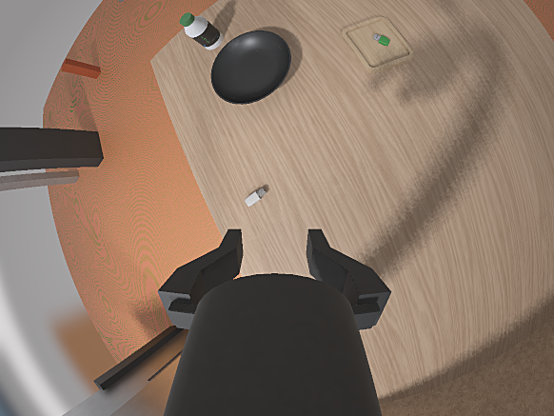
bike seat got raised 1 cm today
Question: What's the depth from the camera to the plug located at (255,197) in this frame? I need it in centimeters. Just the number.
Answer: 40.2

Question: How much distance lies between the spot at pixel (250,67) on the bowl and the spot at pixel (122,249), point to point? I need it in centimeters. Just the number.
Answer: 223.2

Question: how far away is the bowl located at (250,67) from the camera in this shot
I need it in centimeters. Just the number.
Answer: 37.9

